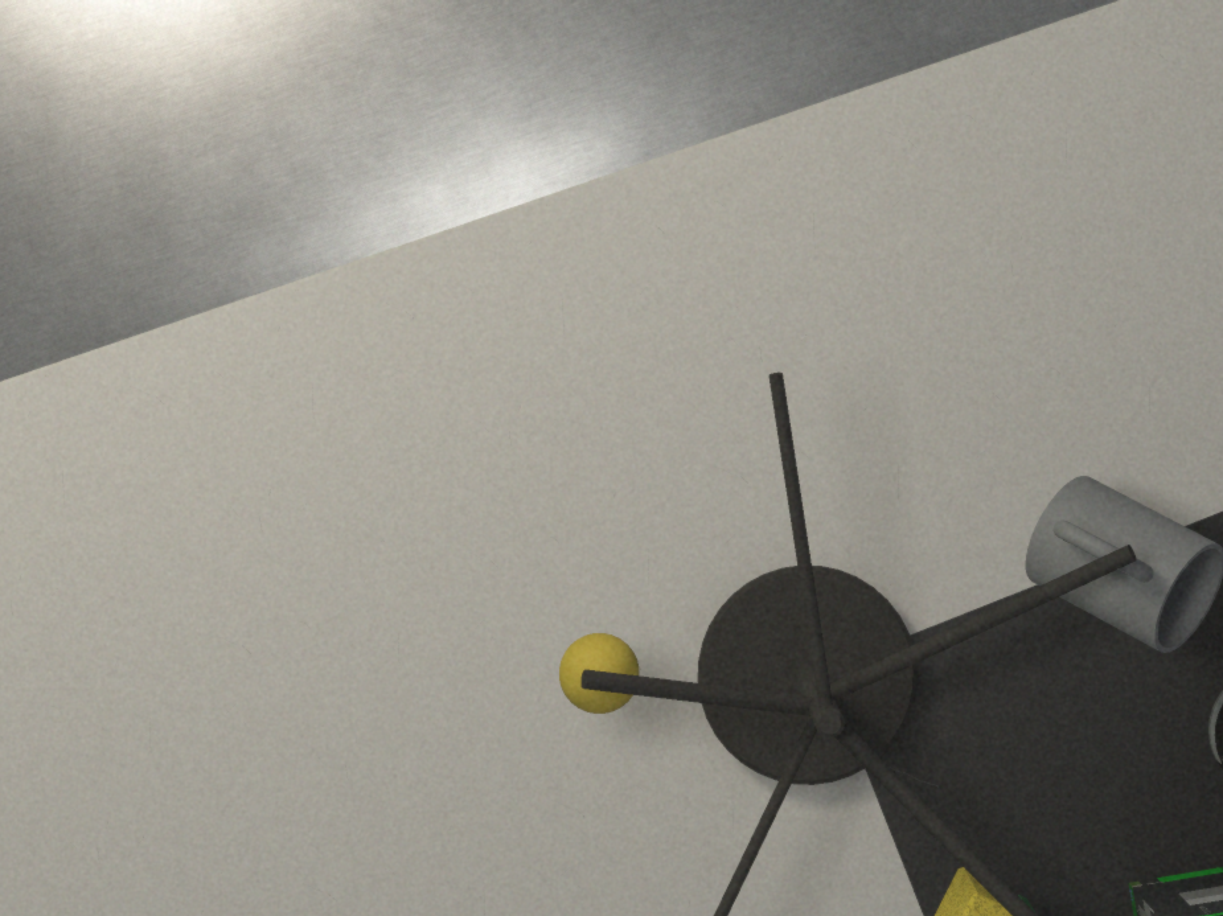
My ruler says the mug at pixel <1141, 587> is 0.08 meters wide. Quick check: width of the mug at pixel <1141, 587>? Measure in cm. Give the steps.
True span ~ 8.0 cm (as stated)
So the width is 8.0 cm.
